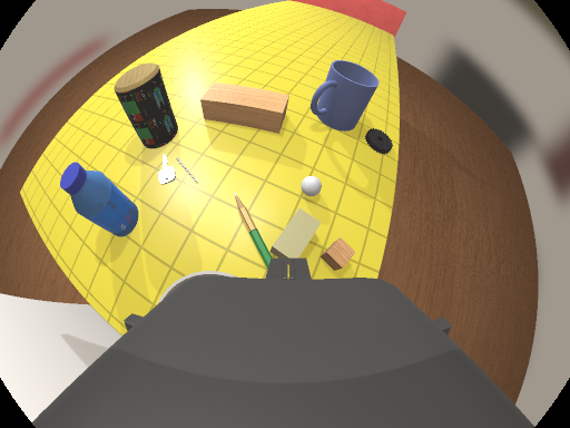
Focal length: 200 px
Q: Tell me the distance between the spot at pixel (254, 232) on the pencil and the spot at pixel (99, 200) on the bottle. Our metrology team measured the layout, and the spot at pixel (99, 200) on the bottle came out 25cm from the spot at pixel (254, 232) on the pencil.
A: 25cm.
